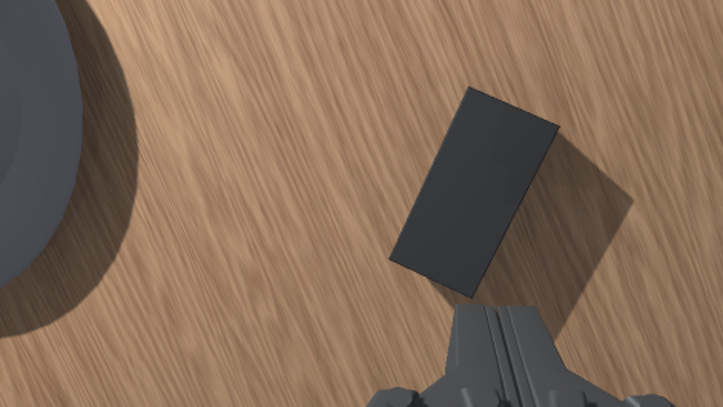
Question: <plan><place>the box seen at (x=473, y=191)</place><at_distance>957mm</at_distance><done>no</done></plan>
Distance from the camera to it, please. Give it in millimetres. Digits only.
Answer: 262

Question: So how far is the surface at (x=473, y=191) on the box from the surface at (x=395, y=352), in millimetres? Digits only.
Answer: 106

